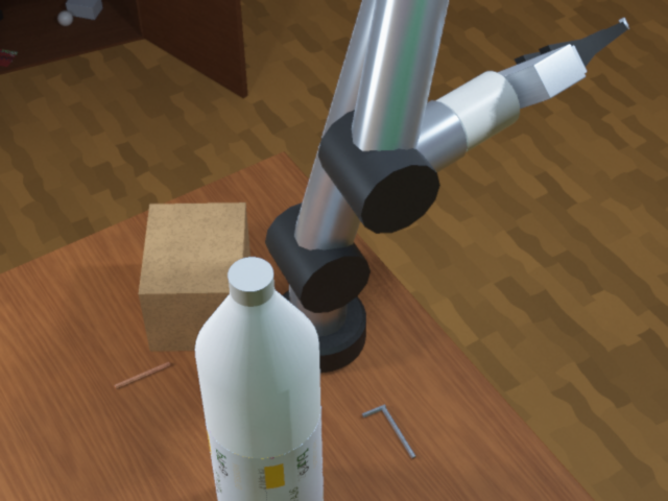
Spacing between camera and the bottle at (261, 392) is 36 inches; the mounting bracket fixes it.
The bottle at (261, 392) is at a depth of 36 inches.
